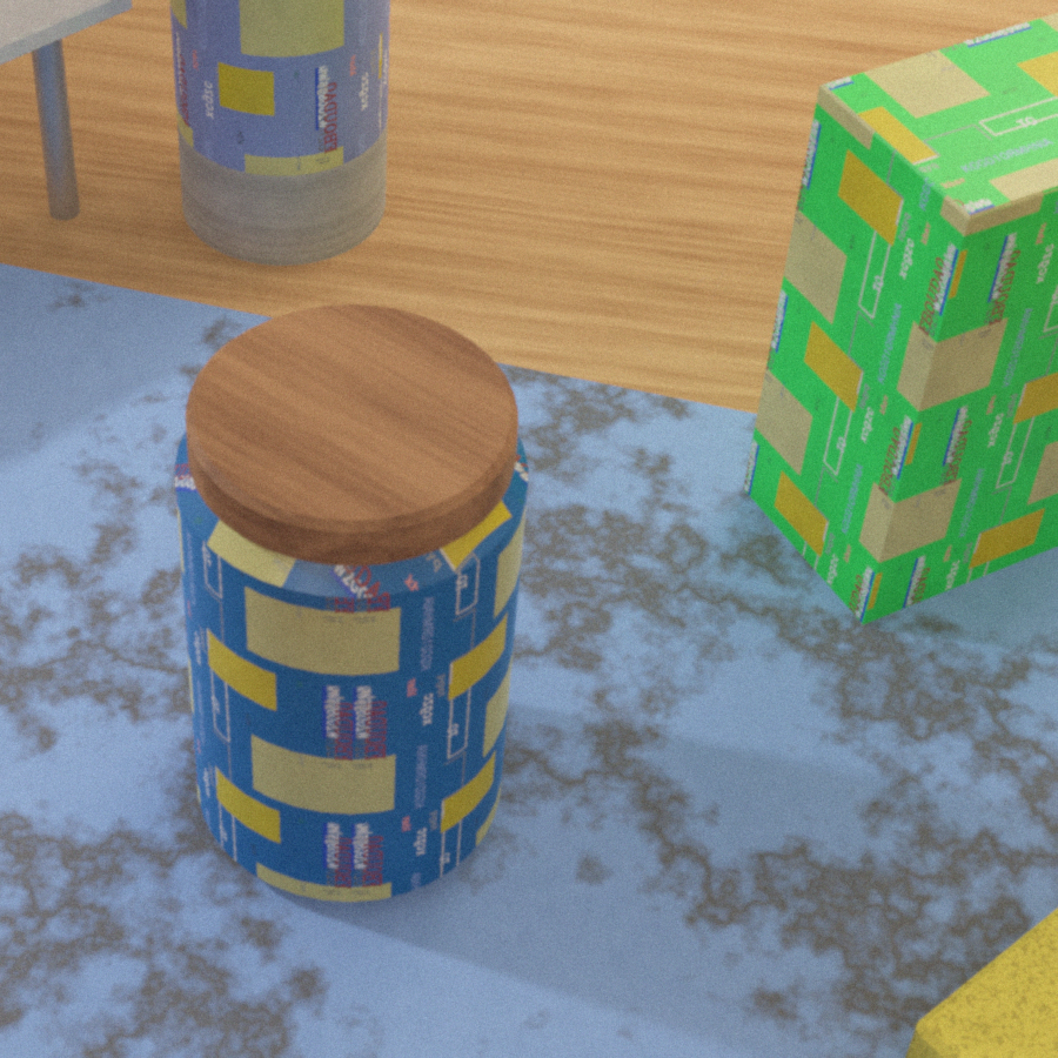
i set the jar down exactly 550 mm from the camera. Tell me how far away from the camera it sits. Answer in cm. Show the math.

Depth ≈ 55.0 cm, as given
So the depth is 55.0 cm.
